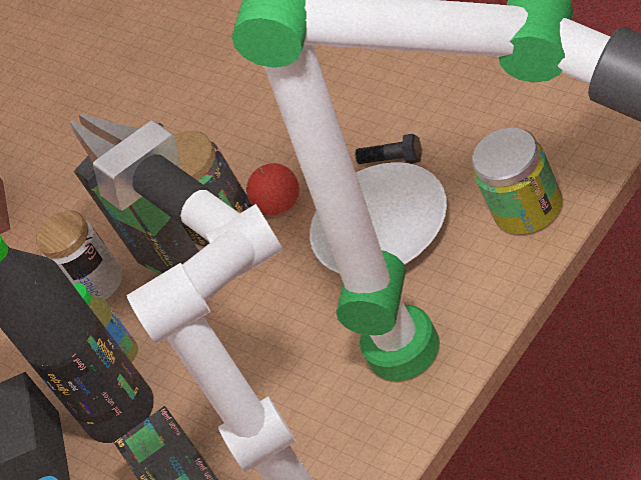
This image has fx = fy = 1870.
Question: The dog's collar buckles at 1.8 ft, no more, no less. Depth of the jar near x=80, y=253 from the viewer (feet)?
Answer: 7.1 ft

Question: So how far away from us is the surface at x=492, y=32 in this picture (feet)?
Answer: 5.6 ft

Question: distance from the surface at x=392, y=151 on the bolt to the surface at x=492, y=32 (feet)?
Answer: 1.7 ft

